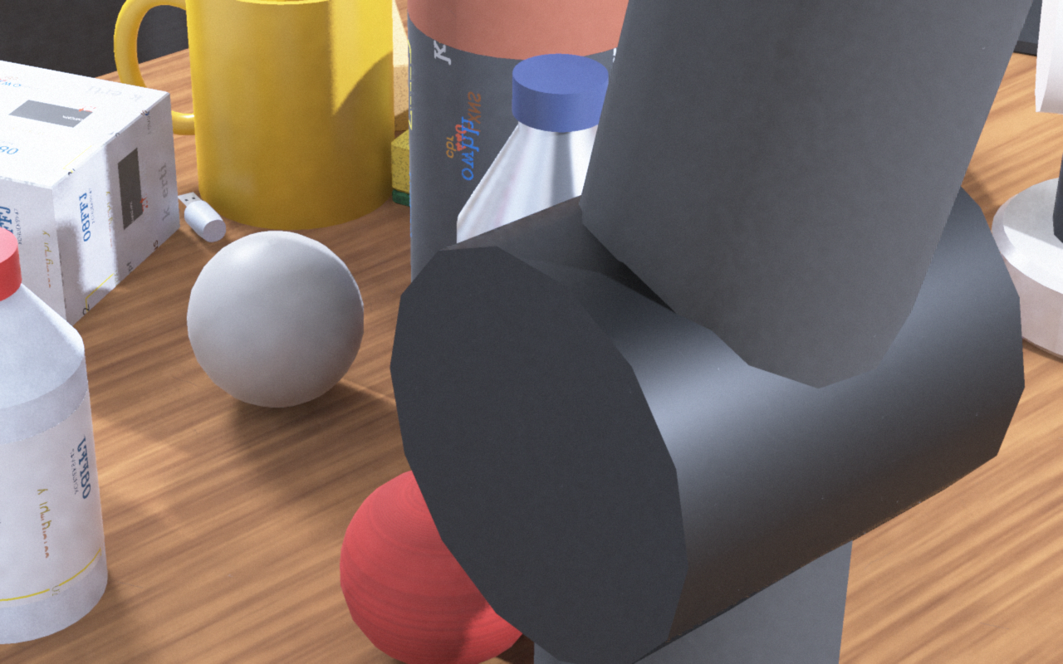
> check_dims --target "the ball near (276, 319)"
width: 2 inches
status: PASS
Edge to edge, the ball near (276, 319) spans 2 inches.
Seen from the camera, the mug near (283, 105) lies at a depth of 28.8 inches.
